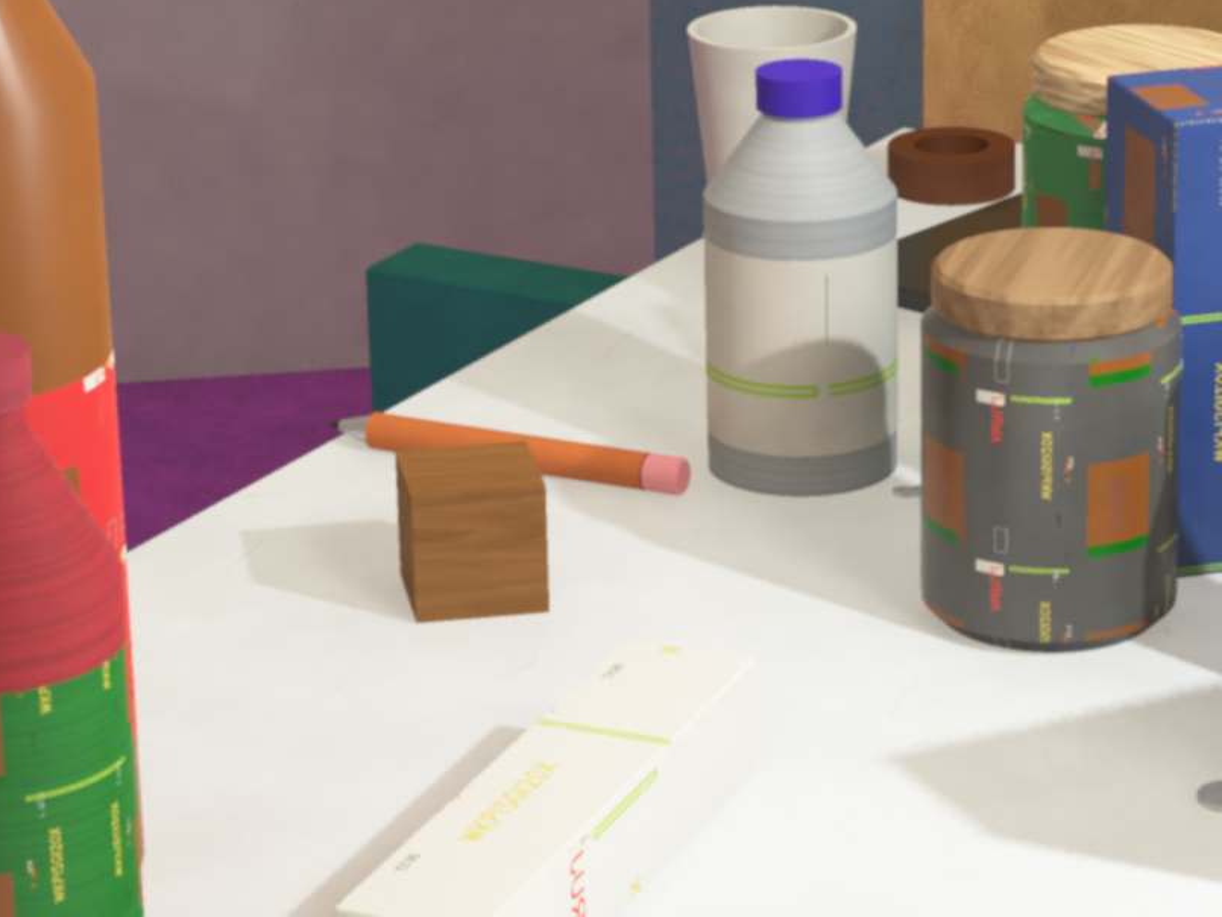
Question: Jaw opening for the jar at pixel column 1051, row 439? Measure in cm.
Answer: 8 centimeters.

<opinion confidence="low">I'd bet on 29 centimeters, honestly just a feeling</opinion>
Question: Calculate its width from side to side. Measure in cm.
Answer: 8 centimeters.

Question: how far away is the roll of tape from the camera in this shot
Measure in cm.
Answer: 184 centimeters.

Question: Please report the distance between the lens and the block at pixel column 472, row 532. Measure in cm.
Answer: 142 centimeters.

